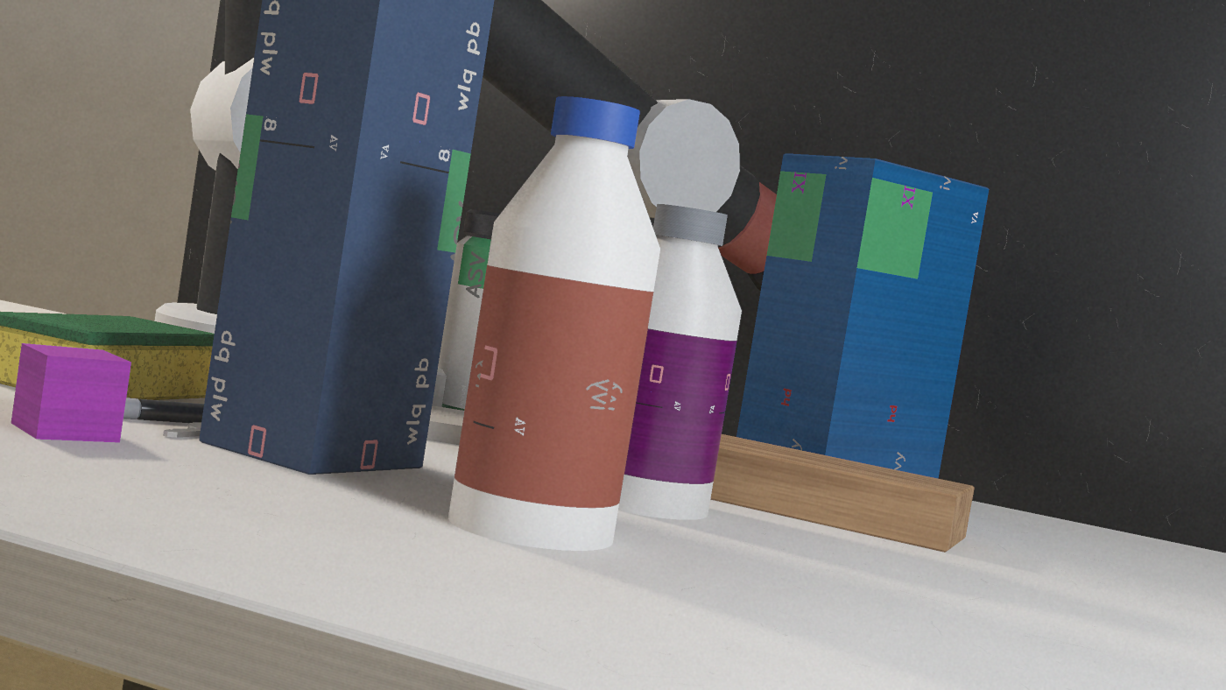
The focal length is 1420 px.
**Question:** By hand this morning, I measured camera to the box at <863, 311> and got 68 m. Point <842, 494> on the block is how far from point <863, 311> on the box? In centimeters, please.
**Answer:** 10.6 cm

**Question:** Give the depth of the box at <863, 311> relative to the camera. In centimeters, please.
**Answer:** That 68 m doesn't fit this picture. I'd estimate 68.4 cm.

